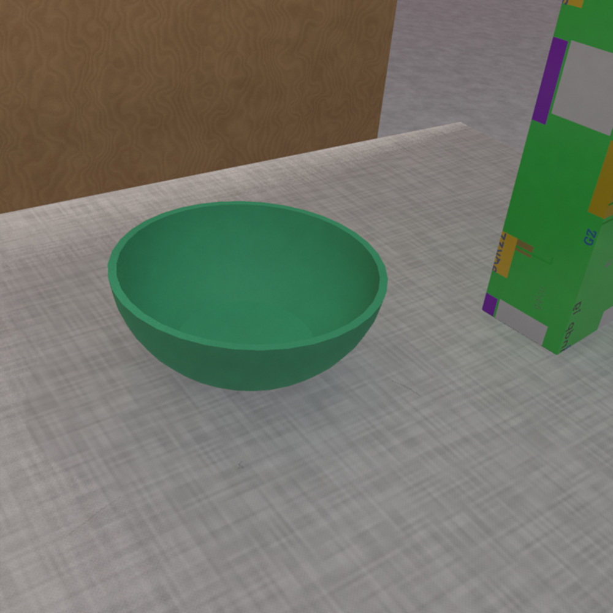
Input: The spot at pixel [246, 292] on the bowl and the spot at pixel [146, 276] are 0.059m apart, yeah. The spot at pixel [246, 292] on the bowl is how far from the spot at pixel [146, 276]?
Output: 0.059m
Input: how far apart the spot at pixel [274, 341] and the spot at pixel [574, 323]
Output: 0.161m
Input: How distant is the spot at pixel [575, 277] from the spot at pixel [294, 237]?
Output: 0.151m
